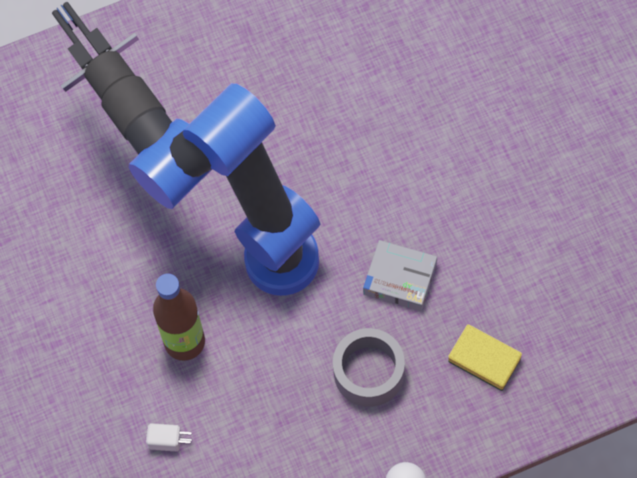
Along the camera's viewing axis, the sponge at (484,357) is 2.69 meters out.
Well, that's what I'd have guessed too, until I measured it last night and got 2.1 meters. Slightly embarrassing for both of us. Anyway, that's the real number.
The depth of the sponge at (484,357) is 2.1 meters.
